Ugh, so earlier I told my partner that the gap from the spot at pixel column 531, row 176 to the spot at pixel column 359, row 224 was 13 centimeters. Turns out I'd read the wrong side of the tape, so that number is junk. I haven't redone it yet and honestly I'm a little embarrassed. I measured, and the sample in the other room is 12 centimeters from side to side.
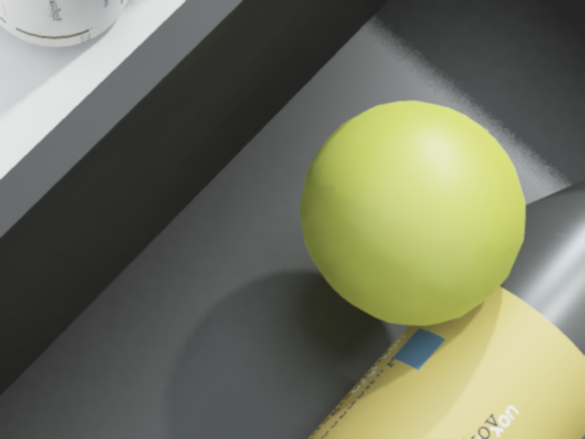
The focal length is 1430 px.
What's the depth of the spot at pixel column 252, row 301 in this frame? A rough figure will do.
58 centimeters
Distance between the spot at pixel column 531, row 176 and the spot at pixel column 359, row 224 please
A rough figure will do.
15 centimeters
